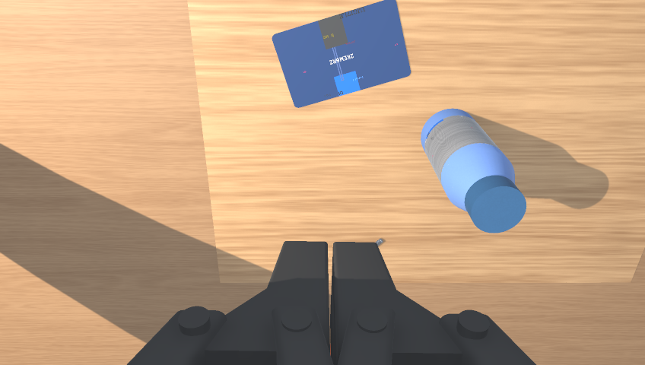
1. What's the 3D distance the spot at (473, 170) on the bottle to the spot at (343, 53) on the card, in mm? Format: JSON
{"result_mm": 122}
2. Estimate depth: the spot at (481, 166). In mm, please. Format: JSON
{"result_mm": 269}
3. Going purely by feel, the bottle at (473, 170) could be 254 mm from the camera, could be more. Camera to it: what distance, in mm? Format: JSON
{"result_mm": 269}
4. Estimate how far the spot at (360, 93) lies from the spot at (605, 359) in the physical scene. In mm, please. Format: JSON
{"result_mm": 373}
